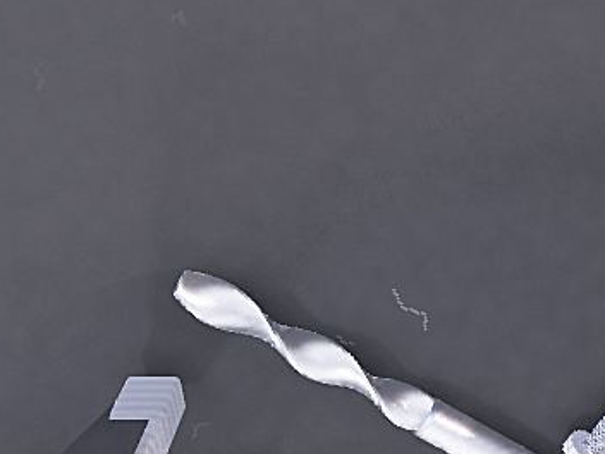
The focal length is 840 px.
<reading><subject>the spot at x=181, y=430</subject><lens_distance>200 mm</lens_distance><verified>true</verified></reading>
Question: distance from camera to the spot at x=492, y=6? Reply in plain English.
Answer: 143 mm.

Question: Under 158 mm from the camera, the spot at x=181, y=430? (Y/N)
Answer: N

